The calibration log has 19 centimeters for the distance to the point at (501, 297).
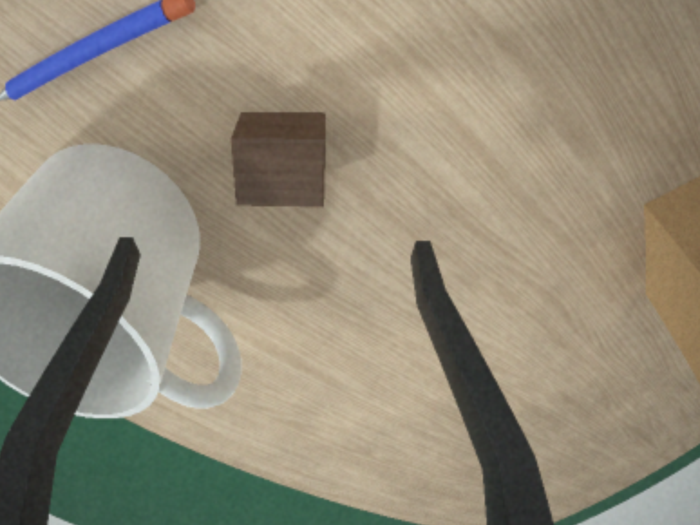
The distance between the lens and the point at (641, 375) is 24 centimeters.
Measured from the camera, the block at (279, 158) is 12 centimeters away.
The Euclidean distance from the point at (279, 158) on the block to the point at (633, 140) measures 12 centimeters.
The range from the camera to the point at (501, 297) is 19 centimeters.
